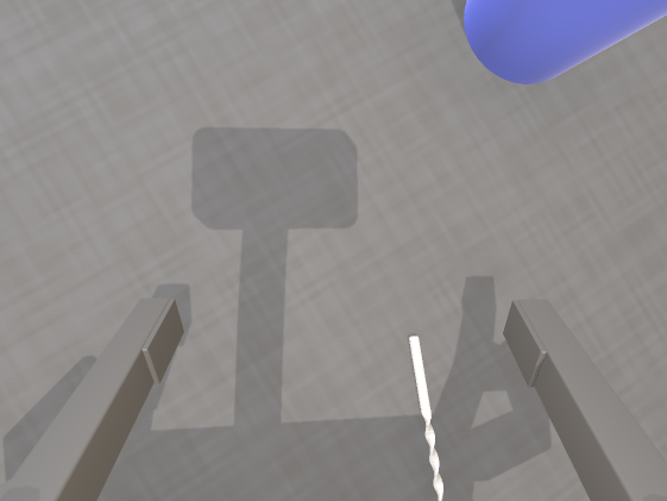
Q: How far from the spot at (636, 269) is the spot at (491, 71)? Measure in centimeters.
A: 9.1
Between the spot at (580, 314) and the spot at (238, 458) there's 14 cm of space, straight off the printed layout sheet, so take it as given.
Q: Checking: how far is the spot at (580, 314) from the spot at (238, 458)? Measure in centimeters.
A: 14
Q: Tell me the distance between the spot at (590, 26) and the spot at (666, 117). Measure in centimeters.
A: 8.1
